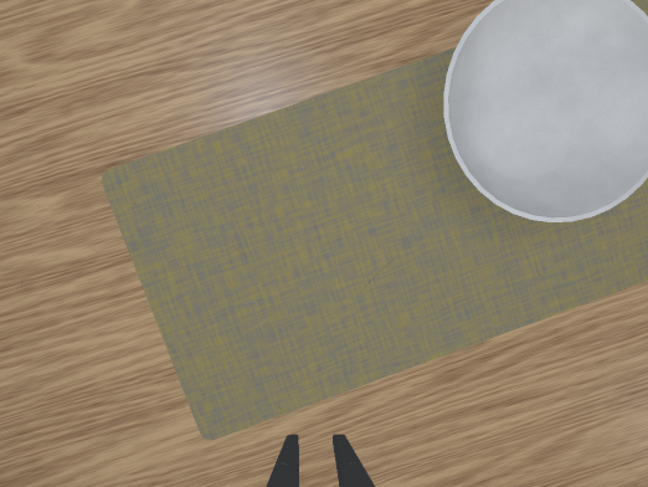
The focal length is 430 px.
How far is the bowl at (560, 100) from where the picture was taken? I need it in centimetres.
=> About 31.5cm
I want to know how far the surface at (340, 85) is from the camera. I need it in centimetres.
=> About 30.7cm
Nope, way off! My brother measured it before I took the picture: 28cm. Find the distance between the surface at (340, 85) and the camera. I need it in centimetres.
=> 28cm
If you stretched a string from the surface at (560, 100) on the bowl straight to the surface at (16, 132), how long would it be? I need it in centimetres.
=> About 34.5cm
